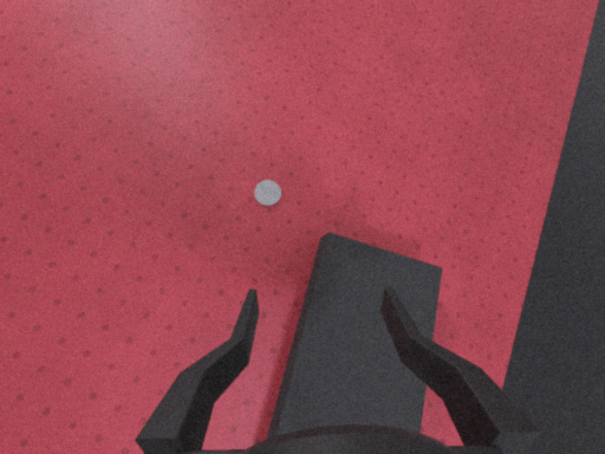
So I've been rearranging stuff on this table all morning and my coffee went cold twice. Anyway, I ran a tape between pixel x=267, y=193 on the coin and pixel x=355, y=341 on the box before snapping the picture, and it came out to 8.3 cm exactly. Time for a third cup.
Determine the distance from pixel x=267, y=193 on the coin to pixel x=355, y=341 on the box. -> 8.3 cm
